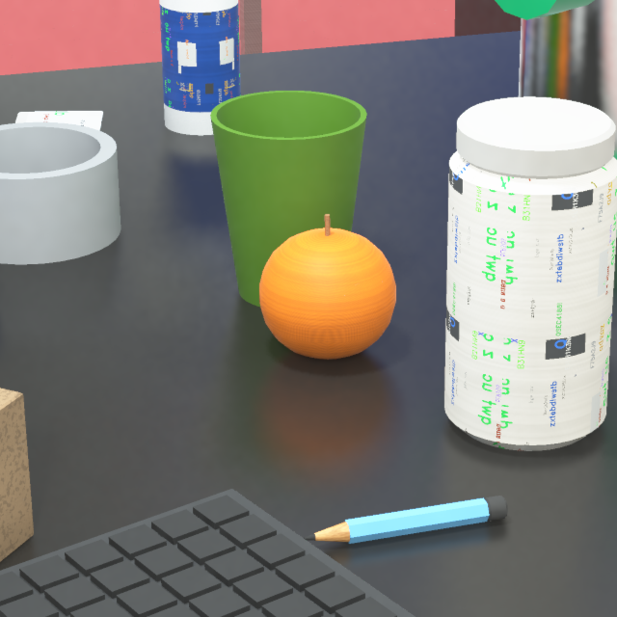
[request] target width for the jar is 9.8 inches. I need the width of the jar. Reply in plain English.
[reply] Around 2.8 inches across.
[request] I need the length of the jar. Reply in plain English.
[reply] It measures roughly 6 inches.
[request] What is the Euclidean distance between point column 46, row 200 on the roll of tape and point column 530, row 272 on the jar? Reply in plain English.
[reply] Approximately 12.8 inches.
